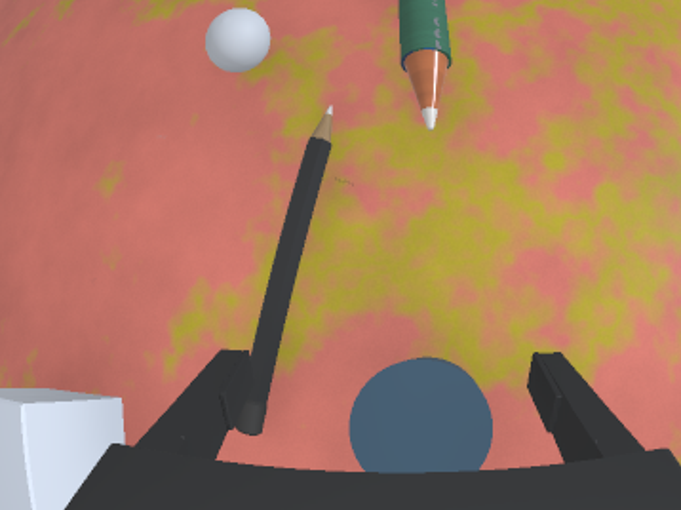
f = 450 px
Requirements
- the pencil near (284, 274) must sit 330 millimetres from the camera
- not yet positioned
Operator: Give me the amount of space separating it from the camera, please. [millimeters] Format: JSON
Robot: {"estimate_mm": 148}
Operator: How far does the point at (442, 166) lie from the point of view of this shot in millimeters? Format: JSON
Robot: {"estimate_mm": 152}
